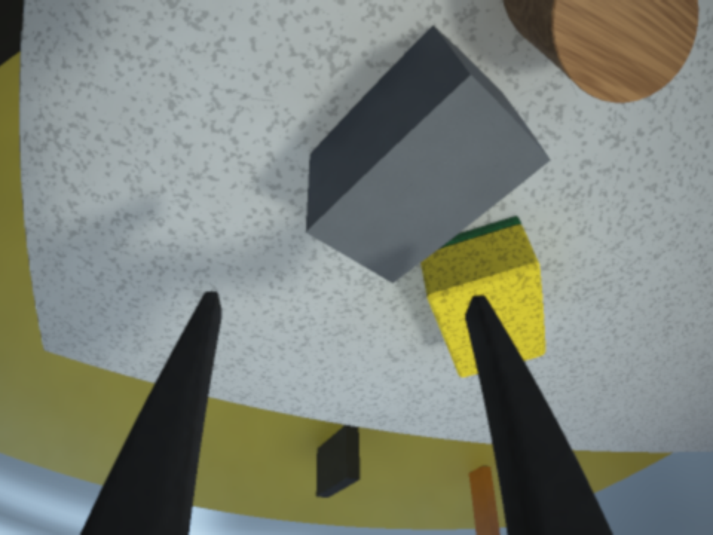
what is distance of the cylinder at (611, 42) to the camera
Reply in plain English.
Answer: The camera sees the cylinder at (611, 42) at a depth of 0.114m.
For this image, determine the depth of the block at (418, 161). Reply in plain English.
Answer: The block at (418, 161) is at a depth of 0.139m.
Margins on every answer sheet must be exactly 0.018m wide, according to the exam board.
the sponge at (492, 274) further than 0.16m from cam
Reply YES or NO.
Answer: YES.
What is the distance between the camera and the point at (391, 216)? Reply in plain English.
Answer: Along the camera's viewing axis, the point at (391, 216) is 0.154m out.
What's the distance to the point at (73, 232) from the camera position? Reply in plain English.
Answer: The point at (73, 232) is at a depth of 0.217m.
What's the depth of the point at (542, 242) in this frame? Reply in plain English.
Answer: Measured from the camera, the point at (542, 242) is 0.24m away.
